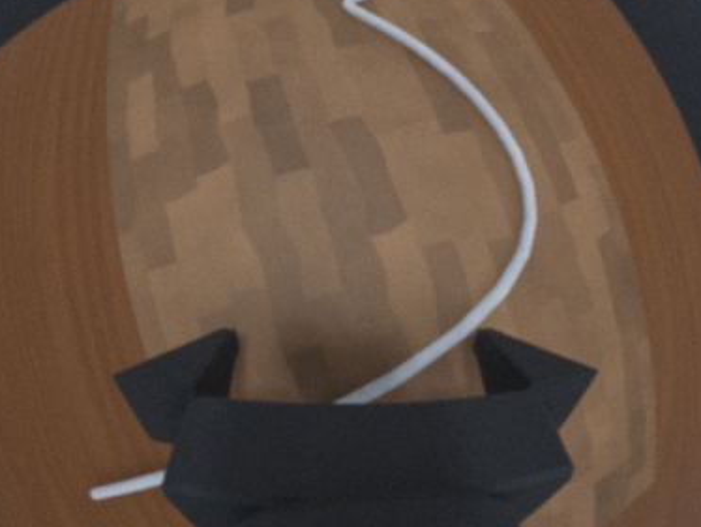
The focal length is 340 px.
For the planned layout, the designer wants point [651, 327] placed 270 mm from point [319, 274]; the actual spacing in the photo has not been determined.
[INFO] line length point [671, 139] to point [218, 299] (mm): 357
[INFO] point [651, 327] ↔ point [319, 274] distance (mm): 221
